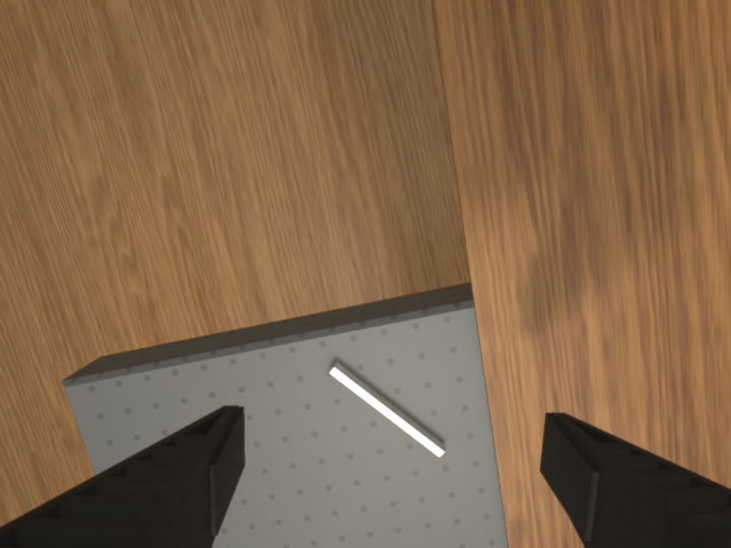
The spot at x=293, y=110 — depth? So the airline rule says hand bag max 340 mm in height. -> 1014 mm.
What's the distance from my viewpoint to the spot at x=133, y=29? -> 1003 mm.
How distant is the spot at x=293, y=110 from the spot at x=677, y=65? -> 948 mm.
